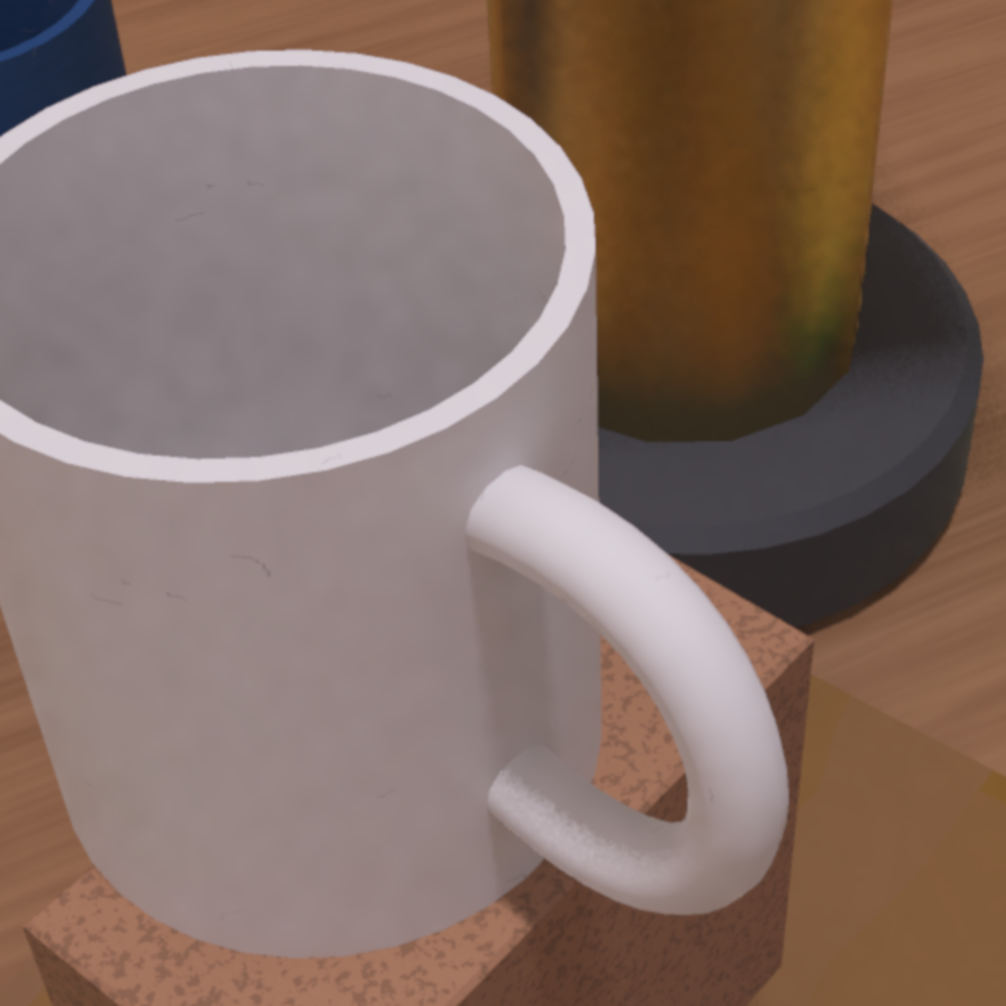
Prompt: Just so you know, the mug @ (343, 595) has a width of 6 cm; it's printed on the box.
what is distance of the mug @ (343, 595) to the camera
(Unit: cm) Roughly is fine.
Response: roughly 18 cm

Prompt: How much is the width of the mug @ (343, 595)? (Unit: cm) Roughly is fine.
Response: 6 cm

